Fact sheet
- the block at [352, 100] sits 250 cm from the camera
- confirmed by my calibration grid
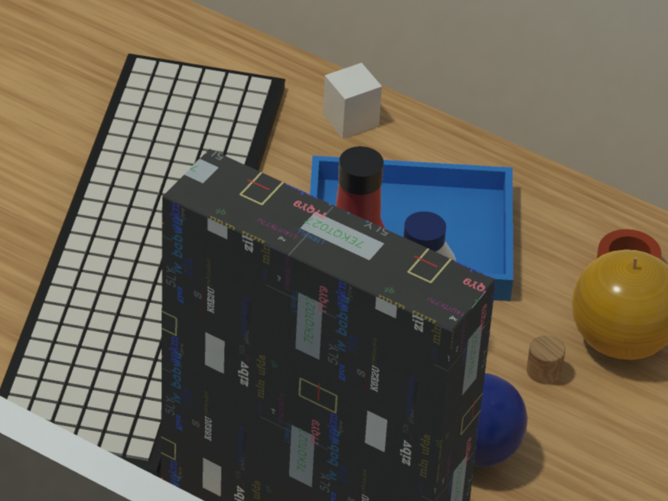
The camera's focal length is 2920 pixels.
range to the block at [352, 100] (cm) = 250
